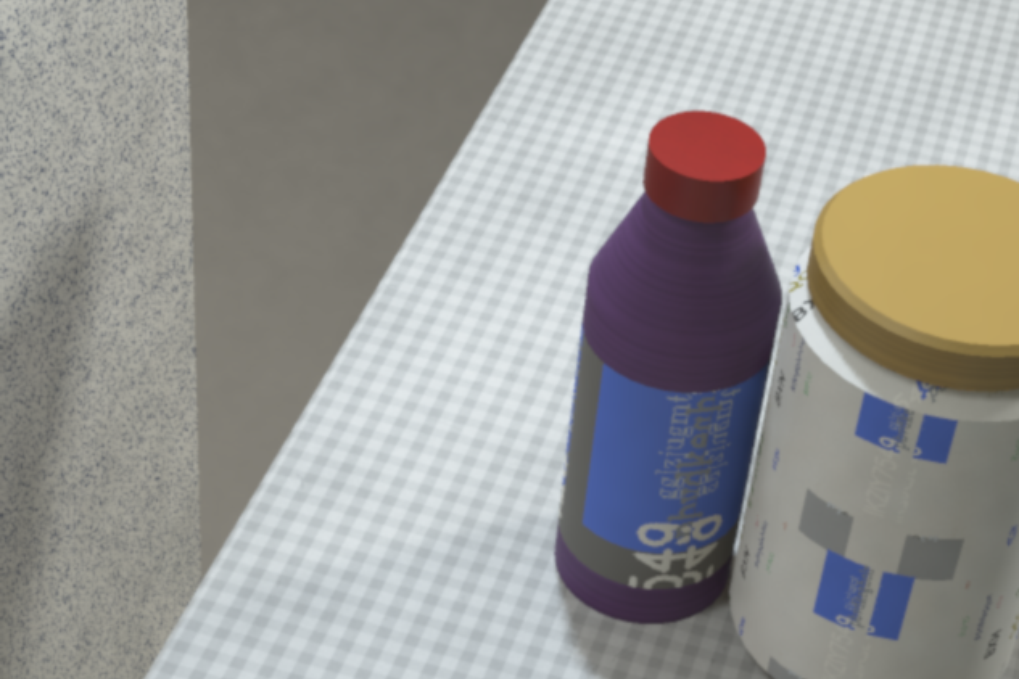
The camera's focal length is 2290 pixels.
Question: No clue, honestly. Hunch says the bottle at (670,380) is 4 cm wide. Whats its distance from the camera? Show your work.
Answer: True span: about 5.0 cm
Edges: (579, 355), (767, 379)
Span in pixels = sqrt((767 - 579)^2 + (379 - 355)^2) = 190 px
Depth = focal length * true span / span in pixels = 2290 * 5.0 / 190 = 60.3 cm
